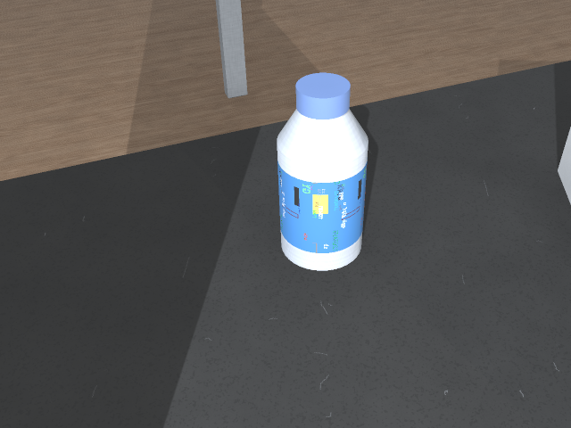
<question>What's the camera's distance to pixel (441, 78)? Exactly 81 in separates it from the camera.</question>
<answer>81 in</answer>
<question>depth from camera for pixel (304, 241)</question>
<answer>15.1 in</answer>
